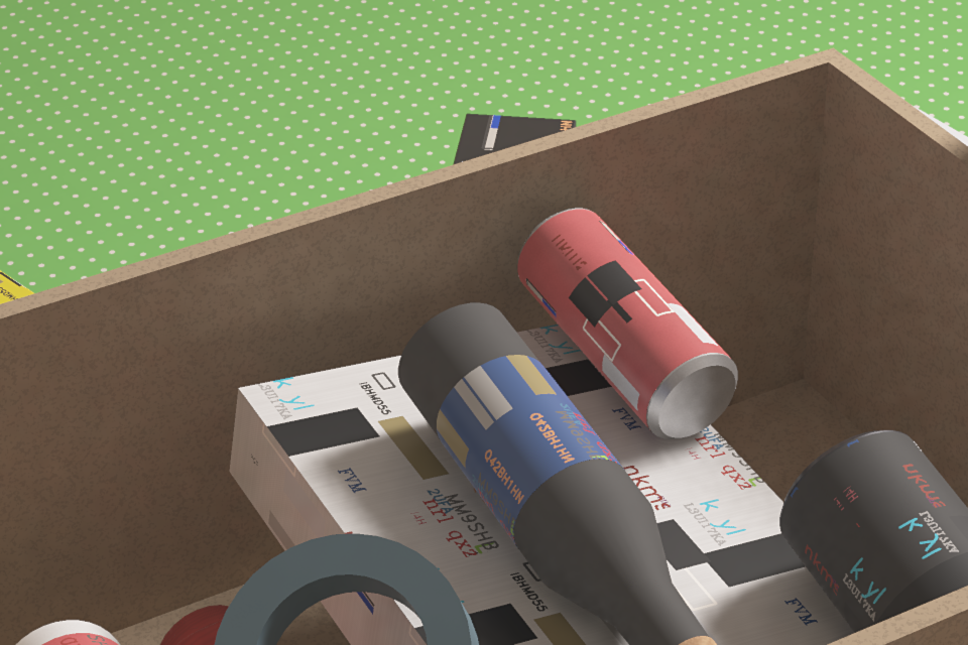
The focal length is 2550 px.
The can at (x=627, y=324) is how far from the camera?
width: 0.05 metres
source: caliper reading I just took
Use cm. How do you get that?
True size ~ 5.0 cm (your figure)
Edge pixels: (588, 358), (664, 287)
Size in the image = sqrt((664 - 588)**2 + (358 - 287)**2) = 104 px
Distance from the camera = focal length * true size / size in the image = 2550 * 5.0 / 104 = 122.6 cm
